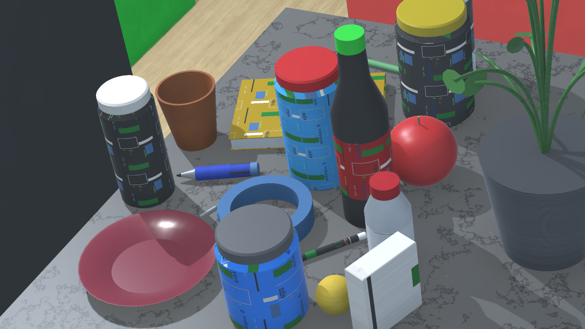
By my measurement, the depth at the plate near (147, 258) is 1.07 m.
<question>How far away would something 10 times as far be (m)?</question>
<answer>10.7 m</answer>
